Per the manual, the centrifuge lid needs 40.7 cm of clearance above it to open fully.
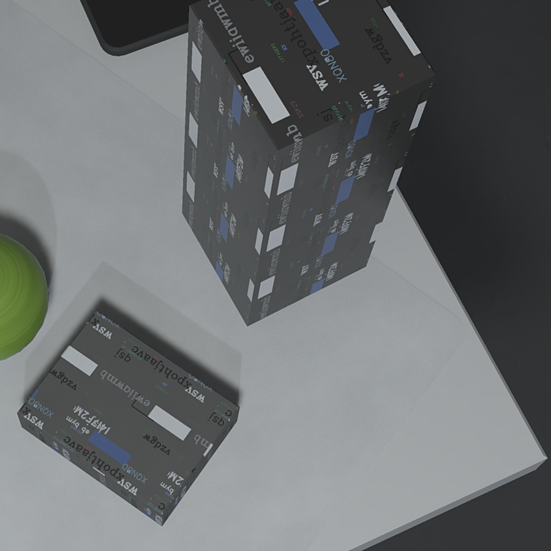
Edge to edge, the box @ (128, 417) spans 8.7 cm.
